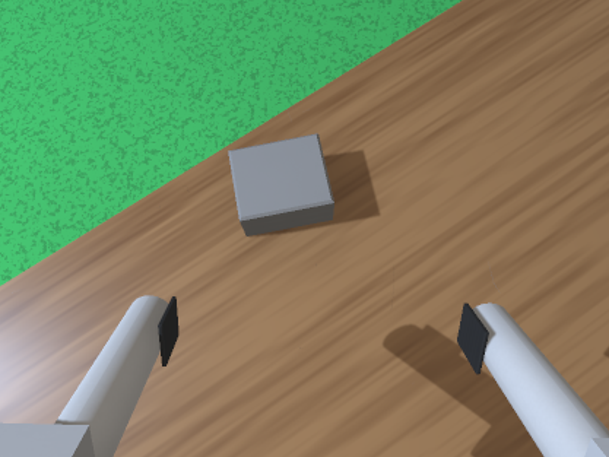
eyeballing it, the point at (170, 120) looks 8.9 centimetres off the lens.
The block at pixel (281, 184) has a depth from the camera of 21.7 centimetres.
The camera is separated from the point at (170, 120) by 26.2 centimetres.
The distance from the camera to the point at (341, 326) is 22 centimetres.
